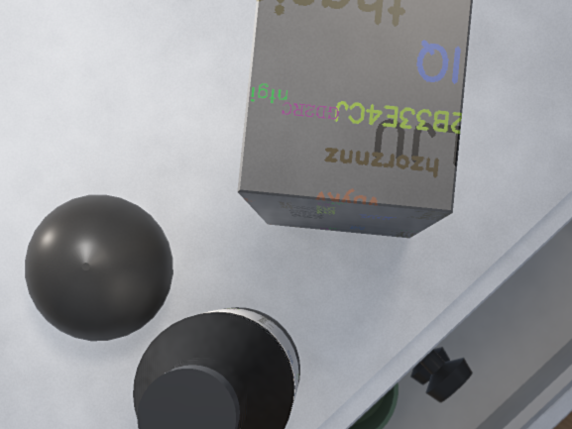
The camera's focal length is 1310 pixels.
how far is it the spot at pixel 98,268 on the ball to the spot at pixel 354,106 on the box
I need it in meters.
~0.19 metres
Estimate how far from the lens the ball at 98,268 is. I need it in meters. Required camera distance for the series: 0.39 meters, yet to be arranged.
~0.566 metres
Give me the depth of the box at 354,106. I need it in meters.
~0.416 metres
